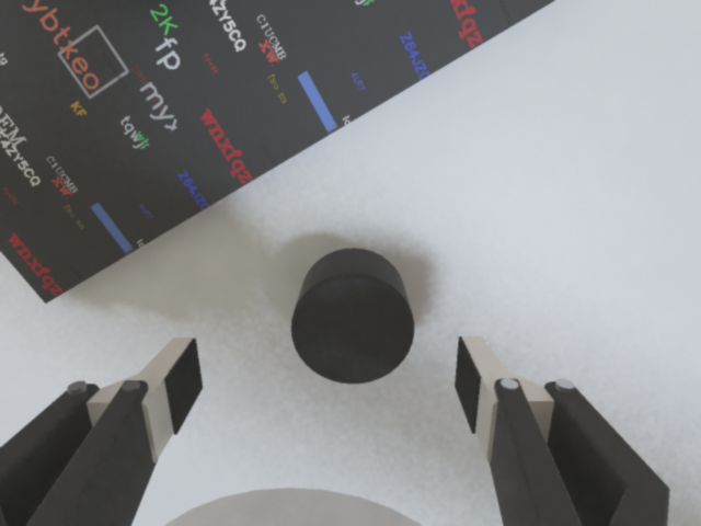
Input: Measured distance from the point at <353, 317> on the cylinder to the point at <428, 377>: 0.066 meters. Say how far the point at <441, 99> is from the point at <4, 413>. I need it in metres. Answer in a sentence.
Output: Measured in 3D, the distance from the point at <441, 99> to the point at <4, 413> is 0.243 meters.
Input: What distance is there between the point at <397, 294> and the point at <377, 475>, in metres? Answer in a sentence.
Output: The point at <397, 294> and the point at <377, 475> are 0.116 meters apart.
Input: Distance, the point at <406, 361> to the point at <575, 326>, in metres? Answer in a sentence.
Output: The direct distance between the point at <406, 361> and the point at <575, 326> works out to 0.075 meters.
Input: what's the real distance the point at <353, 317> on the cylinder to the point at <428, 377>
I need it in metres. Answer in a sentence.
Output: The direct distance between the point at <353, 317> on the cylinder and the point at <428, 377> works out to 0.066 meters.
